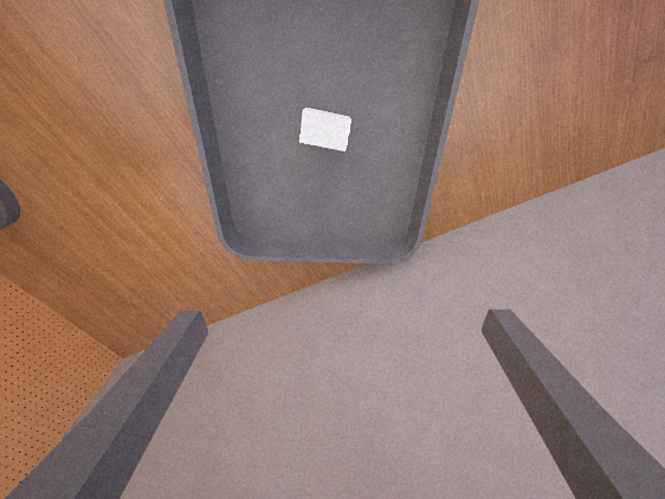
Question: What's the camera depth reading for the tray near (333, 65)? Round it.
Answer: 0.28 m

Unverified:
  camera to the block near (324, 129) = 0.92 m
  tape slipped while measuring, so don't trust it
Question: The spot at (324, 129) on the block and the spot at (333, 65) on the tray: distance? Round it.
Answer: 0.07 m

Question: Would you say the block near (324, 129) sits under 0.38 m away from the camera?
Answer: Yes

